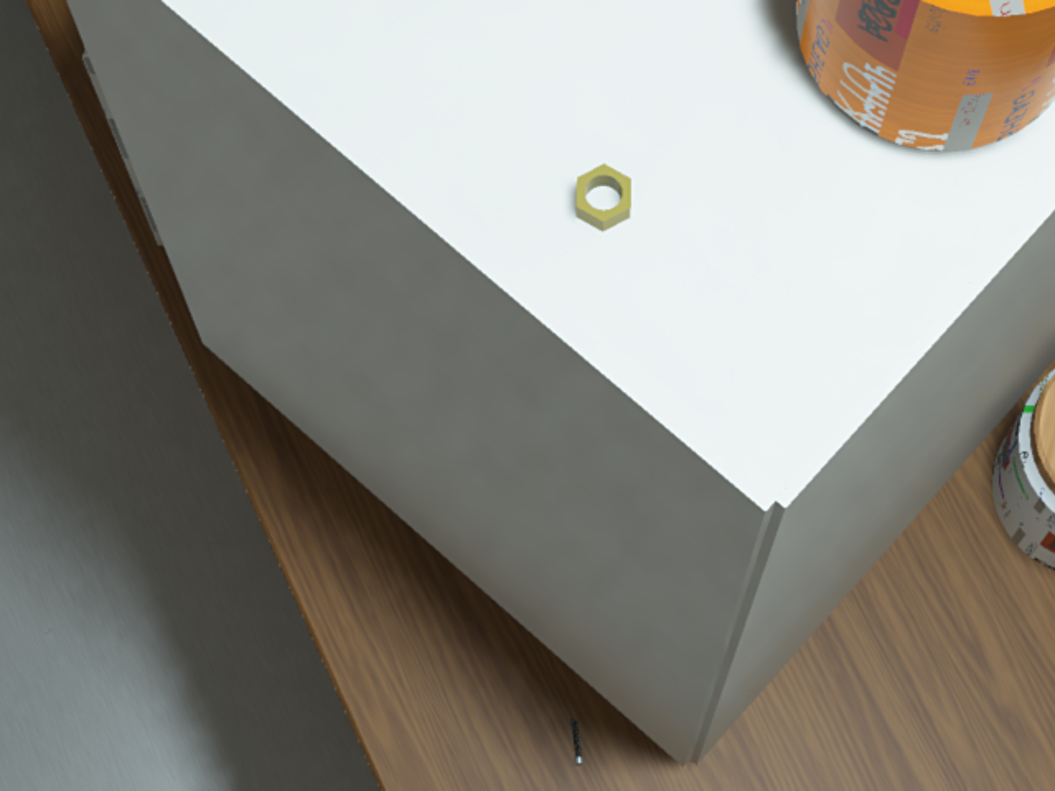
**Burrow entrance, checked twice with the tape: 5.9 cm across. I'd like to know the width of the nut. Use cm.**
1.5 cm

